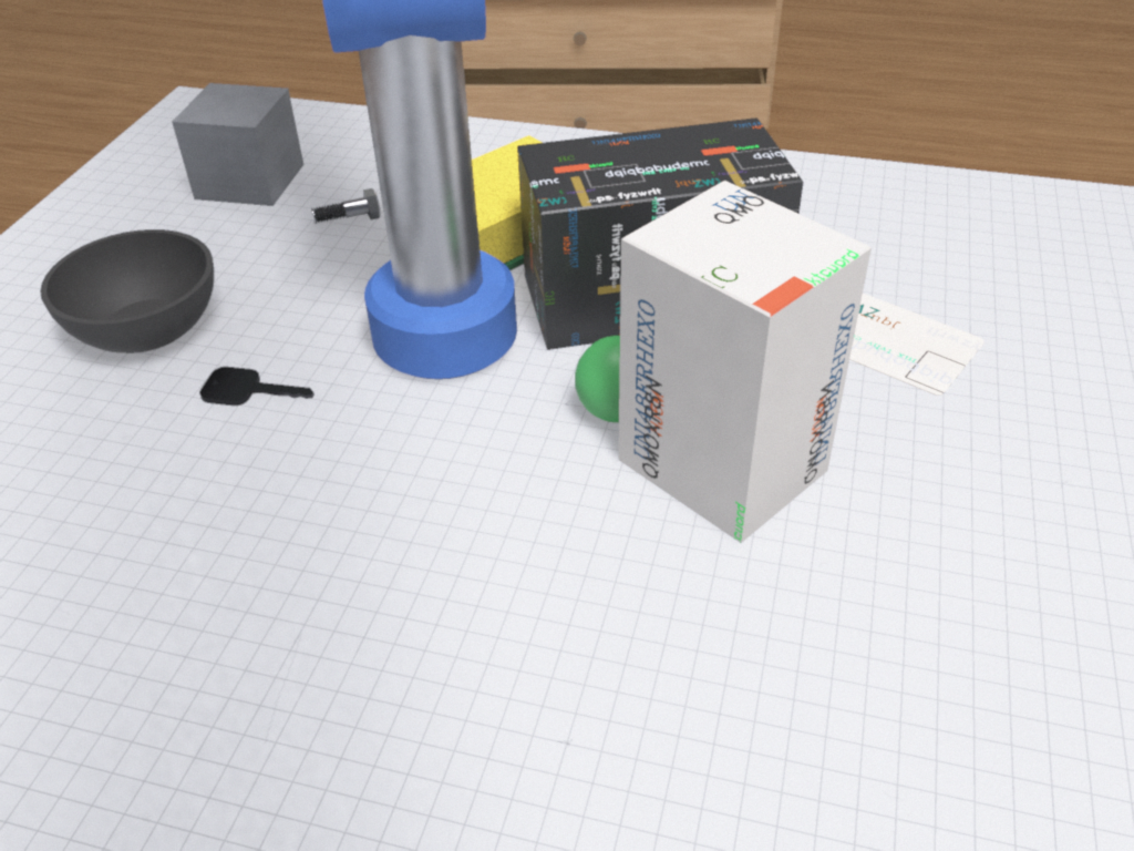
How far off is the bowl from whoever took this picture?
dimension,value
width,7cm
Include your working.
Actual size: about 7.0 cm (as stated)
Endpoints: (45, 304), (213, 280)
Apparent size = sqrt((213 - 45)^2 + (304 - 280)^2) = 170 px
Focal length: about 1080 px
Depth = focal length * actual size / apparent size = 1080 * 7.0 / 170 = 44.5 cm
